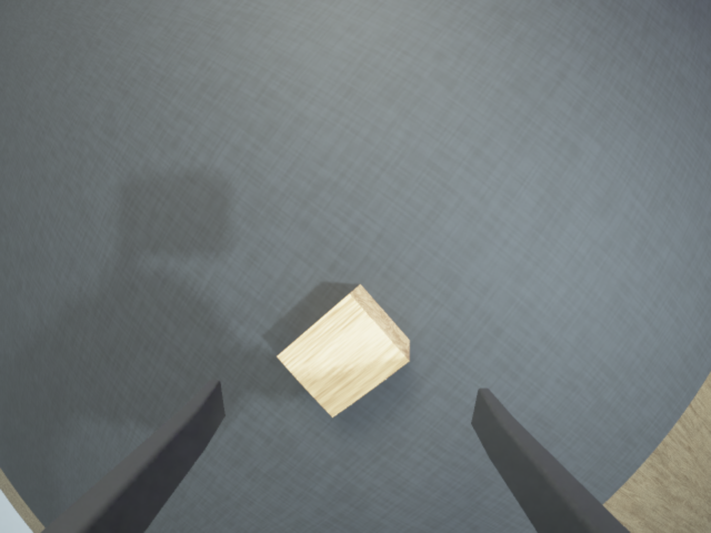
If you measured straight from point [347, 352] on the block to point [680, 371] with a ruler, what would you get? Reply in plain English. About 8.9 in, straight-line.
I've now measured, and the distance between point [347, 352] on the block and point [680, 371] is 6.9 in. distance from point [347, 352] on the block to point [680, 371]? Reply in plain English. I get 6.9 in.
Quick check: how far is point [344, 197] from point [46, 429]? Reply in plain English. 12.9 in
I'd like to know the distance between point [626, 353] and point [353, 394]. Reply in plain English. 5 in
